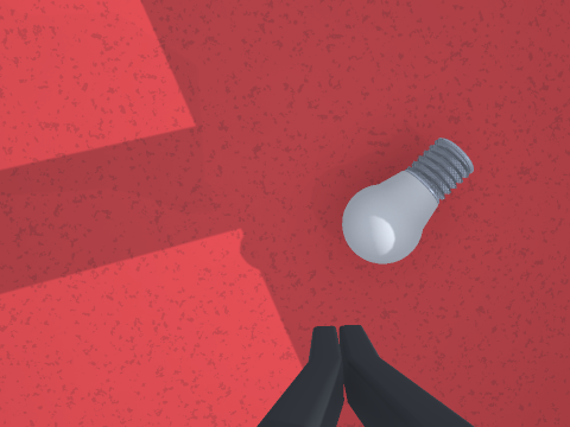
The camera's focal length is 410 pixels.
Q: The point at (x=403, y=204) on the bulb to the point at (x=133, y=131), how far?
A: 14.7 centimetres
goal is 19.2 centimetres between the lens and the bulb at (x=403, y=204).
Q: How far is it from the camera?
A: 19.8 centimetres
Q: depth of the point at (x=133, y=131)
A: 22.7 centimetres
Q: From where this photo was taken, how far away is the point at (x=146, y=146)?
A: 22.8 centimetres
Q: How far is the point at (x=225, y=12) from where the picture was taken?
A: 21.9 centimetres
